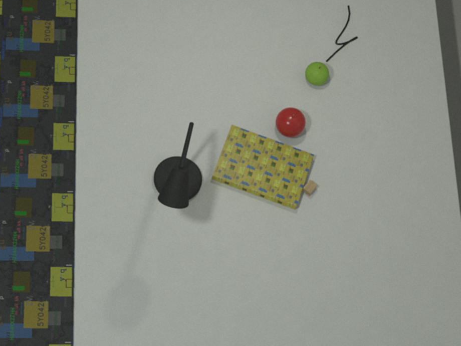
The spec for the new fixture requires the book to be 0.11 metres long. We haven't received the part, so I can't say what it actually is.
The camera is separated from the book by 3.55 metres.
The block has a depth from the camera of 3.55 metres.
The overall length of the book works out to 0.24 metres.
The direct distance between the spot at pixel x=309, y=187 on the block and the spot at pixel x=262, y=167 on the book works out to 0.14 metres.
